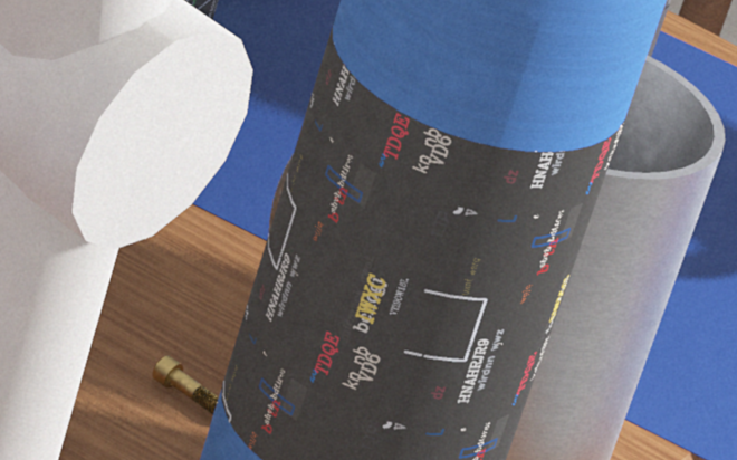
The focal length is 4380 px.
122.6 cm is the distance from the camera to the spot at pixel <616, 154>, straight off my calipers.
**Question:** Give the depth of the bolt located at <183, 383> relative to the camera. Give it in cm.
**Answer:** 119.9

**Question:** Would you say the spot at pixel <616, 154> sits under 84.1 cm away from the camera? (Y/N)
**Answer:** N

